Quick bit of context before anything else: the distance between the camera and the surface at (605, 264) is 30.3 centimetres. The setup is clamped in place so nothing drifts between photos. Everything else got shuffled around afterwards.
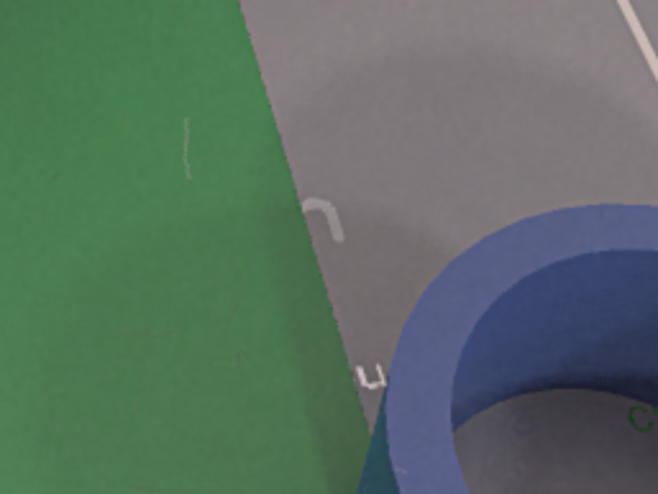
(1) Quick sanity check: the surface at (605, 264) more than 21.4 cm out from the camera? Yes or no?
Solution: yes
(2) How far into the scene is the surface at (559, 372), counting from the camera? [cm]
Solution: 33.7
